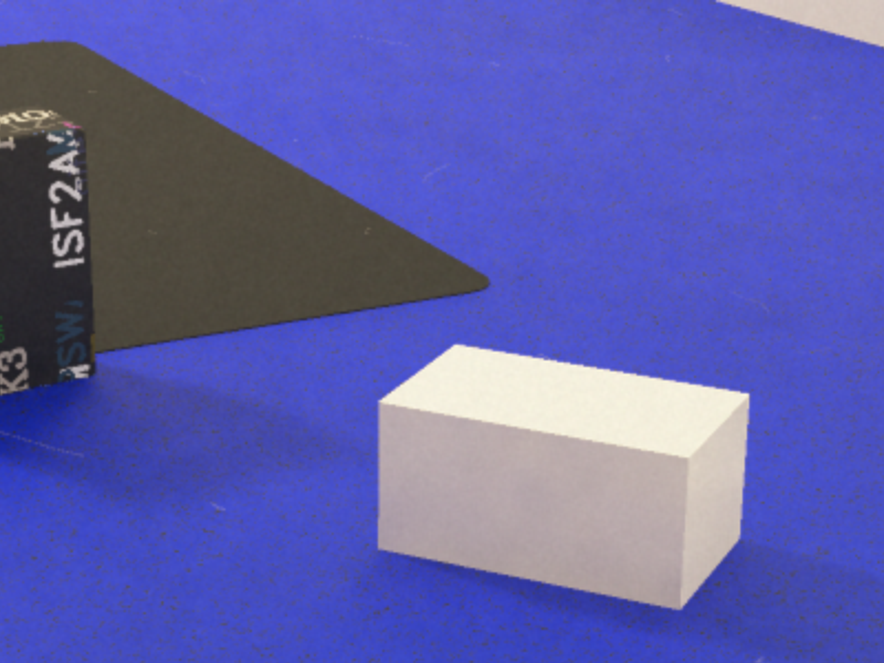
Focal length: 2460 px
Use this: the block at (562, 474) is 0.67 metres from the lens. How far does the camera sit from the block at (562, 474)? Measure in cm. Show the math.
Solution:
Distance ≈ 67.0 cm (your figure)
No estimate is needed, so the answer is 67.0 cm.
